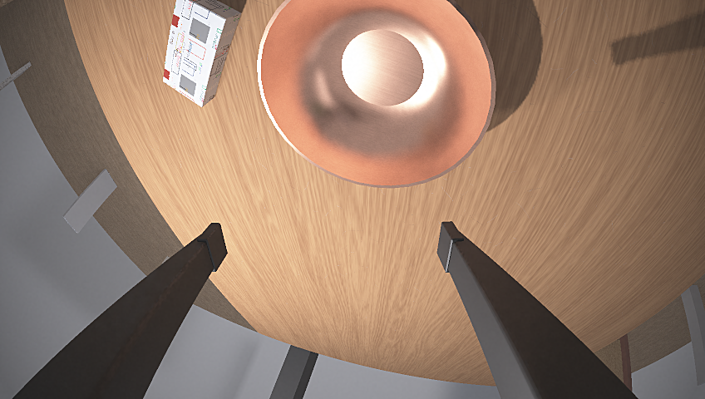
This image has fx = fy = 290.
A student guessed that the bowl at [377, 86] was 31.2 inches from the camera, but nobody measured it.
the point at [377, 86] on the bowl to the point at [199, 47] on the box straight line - 6.8 inches.
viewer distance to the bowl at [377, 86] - 9.1 inches.
